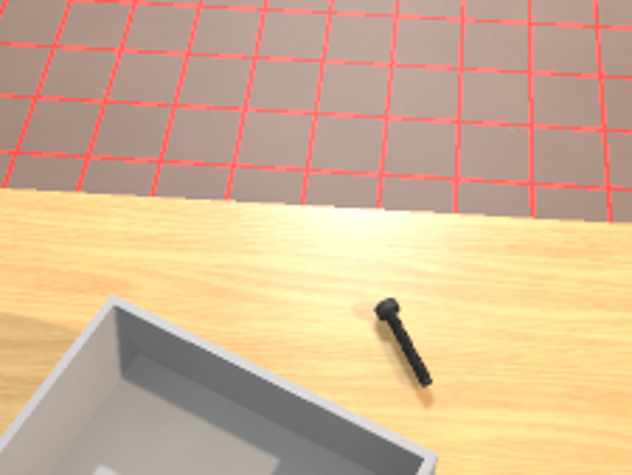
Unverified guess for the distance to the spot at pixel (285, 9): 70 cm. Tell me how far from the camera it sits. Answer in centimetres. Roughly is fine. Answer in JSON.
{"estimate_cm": 54}
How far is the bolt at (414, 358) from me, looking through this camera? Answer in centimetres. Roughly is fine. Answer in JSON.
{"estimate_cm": 40}
